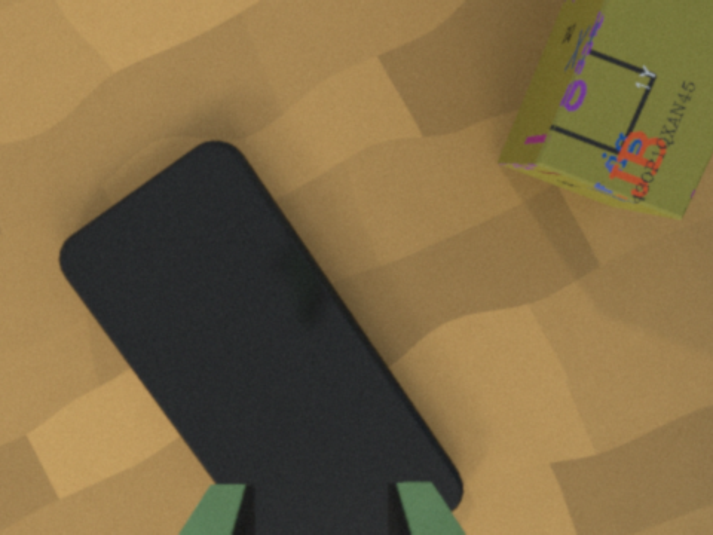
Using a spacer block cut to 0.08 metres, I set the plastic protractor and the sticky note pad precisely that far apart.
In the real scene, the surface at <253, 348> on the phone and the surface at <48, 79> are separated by 0.106 metres, point to point.
